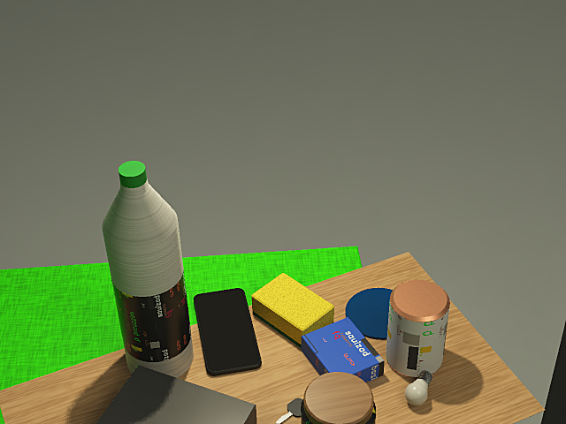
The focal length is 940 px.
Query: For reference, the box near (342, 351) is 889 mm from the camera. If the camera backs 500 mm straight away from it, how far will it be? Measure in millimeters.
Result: 1389
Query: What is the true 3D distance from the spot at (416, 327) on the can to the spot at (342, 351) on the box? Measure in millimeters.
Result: 83
